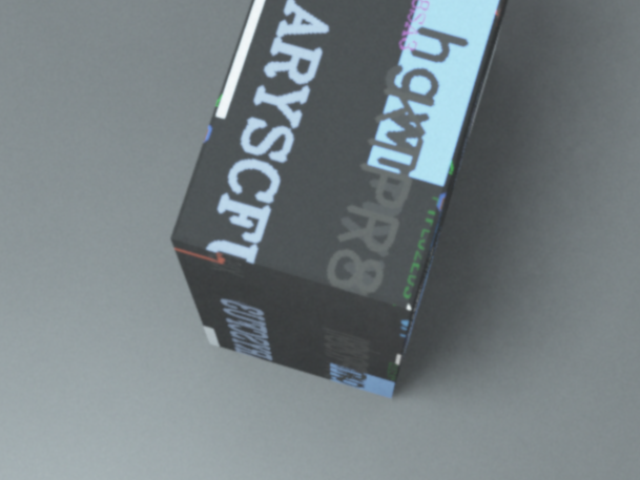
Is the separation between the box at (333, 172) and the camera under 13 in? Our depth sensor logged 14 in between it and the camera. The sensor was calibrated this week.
no
